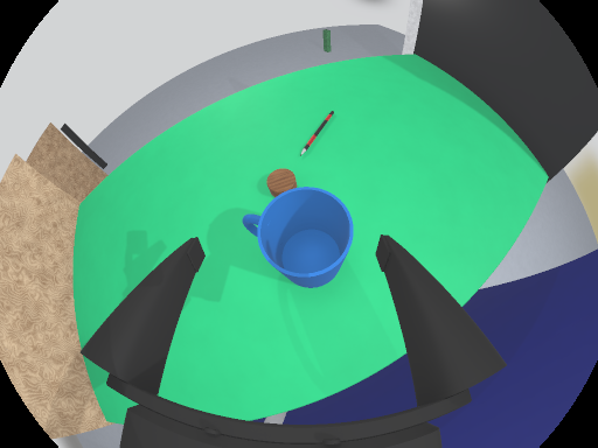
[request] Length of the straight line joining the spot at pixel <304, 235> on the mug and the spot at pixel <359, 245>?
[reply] about 7.8 centimetres
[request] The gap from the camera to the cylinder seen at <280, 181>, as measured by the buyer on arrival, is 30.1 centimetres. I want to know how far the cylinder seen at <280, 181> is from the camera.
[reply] 30.1 centimetres
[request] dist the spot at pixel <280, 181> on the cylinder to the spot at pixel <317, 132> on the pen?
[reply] about 13.4 centimetres
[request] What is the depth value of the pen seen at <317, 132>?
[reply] about 35.4 centimetres
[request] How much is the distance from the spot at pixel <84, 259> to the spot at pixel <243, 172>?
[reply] about 50.7 centimetres
